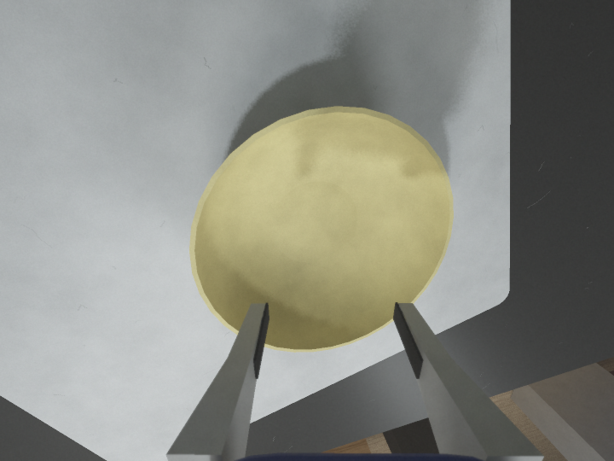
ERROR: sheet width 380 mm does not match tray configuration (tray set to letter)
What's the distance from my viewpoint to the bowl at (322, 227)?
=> 236 mm.
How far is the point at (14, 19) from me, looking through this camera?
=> 146 mm.
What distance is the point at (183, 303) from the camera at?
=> 240 mm.
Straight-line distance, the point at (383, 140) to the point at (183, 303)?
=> 206 mm.
